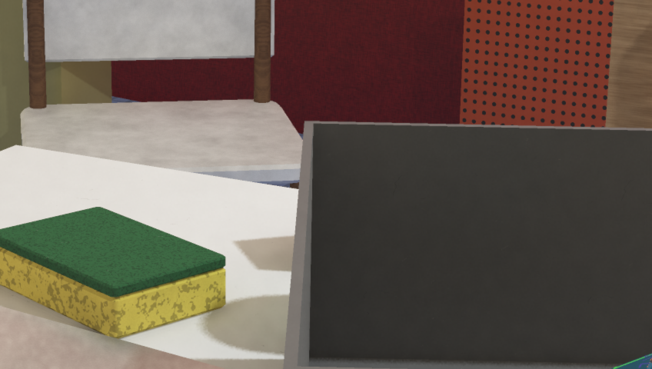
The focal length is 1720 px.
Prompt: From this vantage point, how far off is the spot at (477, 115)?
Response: Approximately 3823 mm.

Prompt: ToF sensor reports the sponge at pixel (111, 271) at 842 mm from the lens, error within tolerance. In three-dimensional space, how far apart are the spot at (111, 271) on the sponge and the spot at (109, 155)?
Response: It comes to 1702 mm.

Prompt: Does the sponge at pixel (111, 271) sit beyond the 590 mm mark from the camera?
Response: yes

